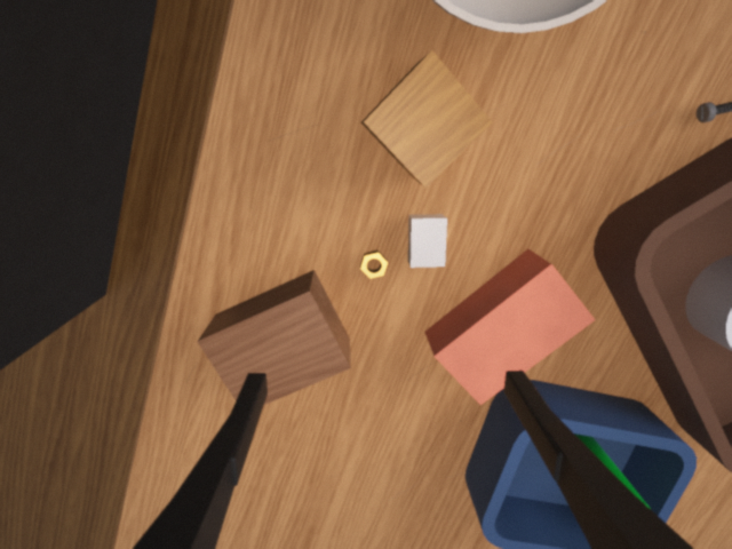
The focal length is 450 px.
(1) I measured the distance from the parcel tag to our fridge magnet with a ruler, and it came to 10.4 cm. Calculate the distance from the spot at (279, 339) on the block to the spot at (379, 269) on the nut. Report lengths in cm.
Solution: 6.4 cm
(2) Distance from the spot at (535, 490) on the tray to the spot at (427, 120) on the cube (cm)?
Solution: 25 cm
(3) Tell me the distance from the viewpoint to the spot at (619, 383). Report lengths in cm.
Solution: 27.6 cm
